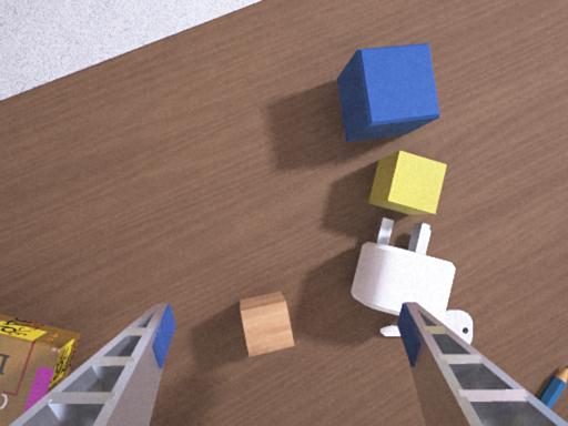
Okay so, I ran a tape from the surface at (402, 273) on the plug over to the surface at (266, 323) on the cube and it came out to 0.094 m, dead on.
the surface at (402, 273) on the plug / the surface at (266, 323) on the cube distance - 0.094 m.
